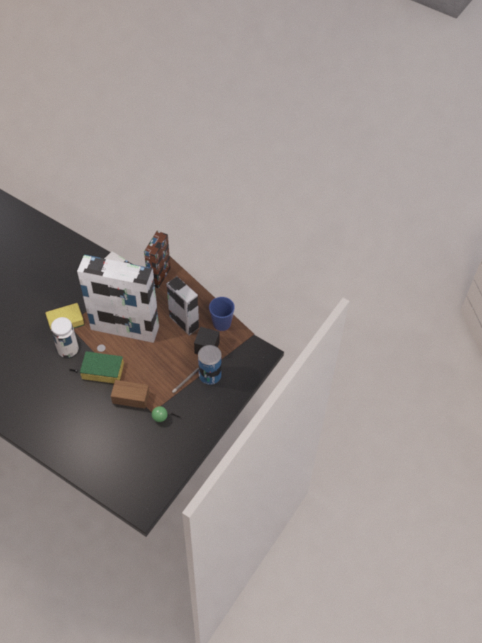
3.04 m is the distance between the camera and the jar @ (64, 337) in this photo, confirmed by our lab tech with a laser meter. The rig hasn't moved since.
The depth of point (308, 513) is 4 m.
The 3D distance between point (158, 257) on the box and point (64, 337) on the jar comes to 0.46 m.
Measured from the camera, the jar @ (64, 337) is 3.04 m away.
